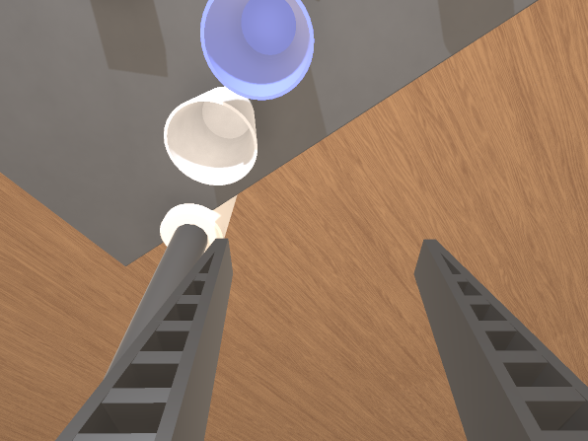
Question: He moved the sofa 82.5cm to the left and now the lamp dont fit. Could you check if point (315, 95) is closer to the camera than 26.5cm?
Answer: No.

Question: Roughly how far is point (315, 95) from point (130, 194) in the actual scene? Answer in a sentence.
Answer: The Euclidean distance from point (315, 95) to point (130, 194) measures 28.7cm.

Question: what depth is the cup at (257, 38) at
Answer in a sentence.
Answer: Relative to the camera, the cup at (257, 38) sits at a depth of 37.6cm.

